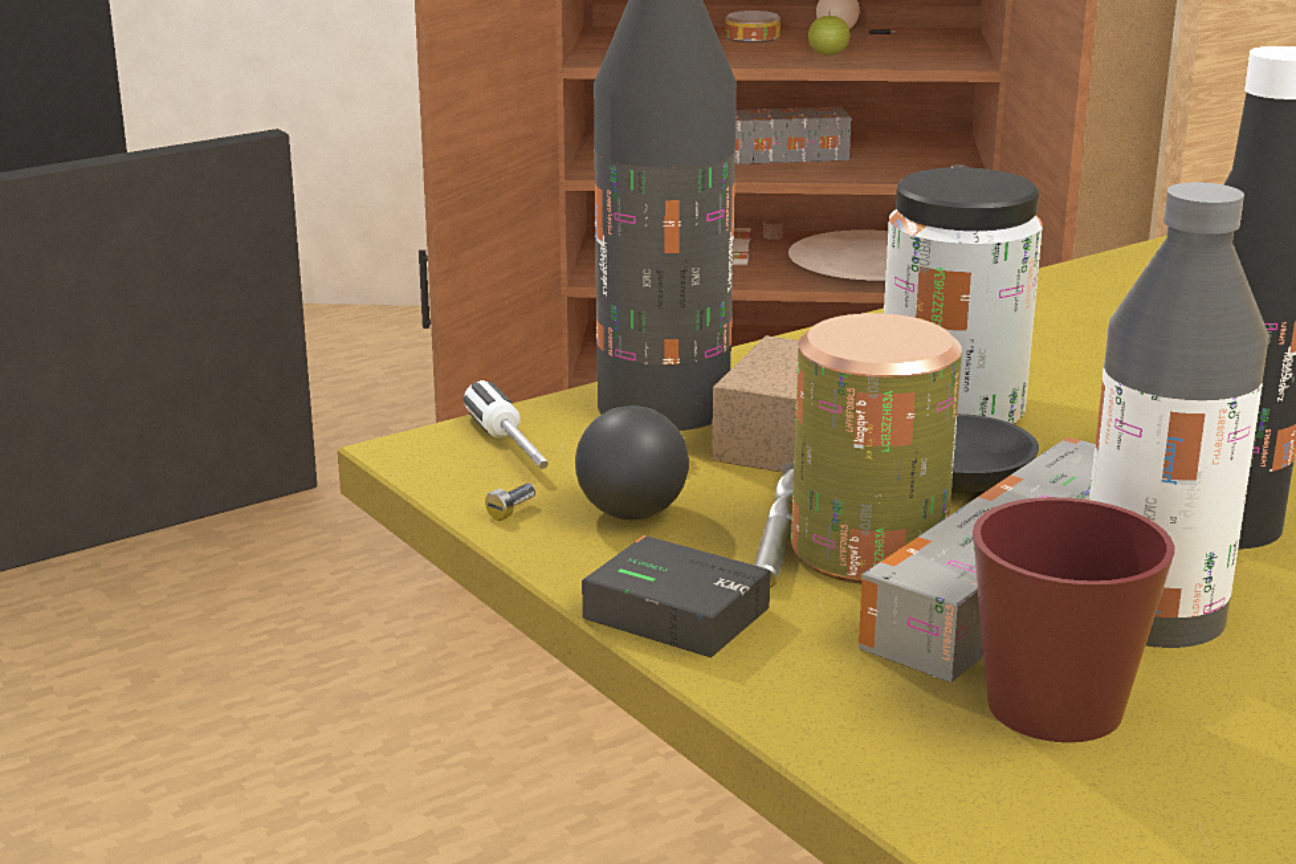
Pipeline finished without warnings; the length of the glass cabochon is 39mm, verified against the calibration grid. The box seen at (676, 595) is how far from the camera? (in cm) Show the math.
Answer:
True size ≈ 7.7 cm
Edges: (591, 572), (757, 618)
Size in the image = √((757 - 591)² + (618 - 572)²) = 172 px
Focal length ≈ 1860 px
Depth = focal length × true size / size in the image = 1860 × 7.7 / 172 = 83.3 cm
